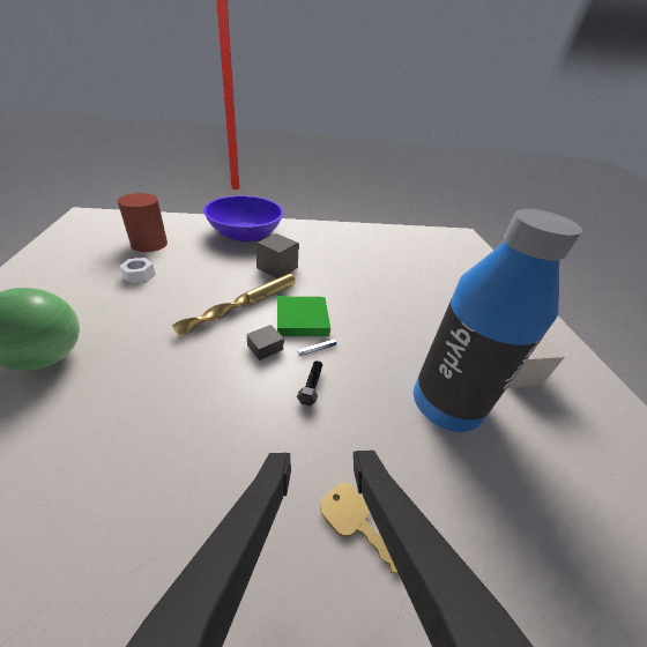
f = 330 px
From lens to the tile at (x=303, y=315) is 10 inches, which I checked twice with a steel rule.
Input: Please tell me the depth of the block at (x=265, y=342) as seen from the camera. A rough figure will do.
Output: Roughly 9 inches.
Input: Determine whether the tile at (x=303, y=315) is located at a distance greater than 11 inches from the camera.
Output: No.
